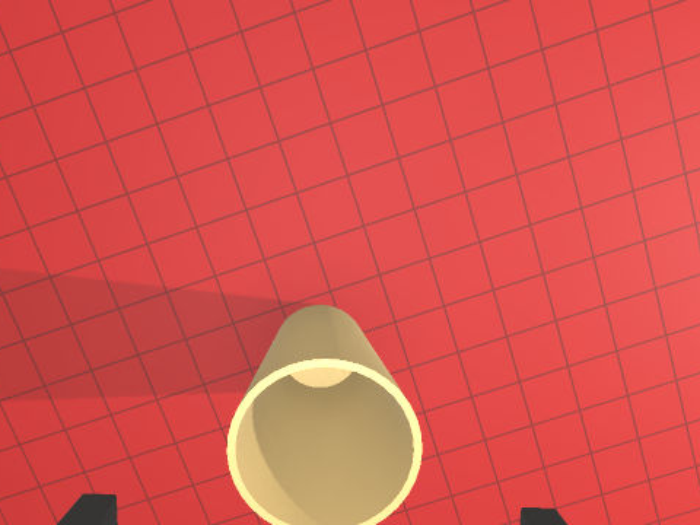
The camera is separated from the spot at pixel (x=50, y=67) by 27 cm.
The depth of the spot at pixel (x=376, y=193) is 29 cm.
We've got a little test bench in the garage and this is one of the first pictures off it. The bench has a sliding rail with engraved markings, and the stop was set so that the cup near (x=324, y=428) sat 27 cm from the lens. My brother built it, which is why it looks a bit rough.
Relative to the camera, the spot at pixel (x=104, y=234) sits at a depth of 29 cm.
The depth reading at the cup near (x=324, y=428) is 27 cm.
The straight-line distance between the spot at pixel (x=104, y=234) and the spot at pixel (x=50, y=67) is 9 cm.
